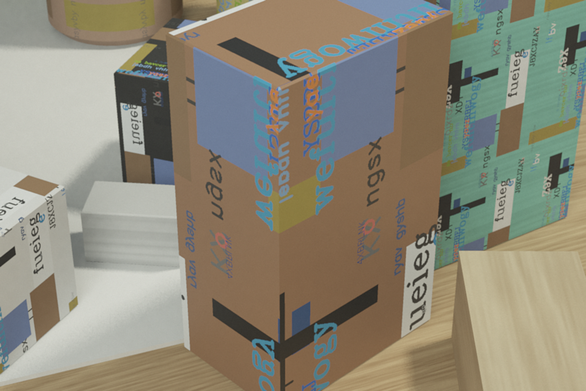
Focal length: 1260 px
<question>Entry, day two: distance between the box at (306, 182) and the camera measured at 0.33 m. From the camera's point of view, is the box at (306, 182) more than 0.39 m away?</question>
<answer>no</answer>
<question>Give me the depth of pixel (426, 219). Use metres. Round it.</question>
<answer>about 0.38 m</answer>
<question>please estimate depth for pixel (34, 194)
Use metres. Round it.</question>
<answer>about 0.38 m</answer>
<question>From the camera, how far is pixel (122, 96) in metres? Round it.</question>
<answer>about 0.44 m</answer>
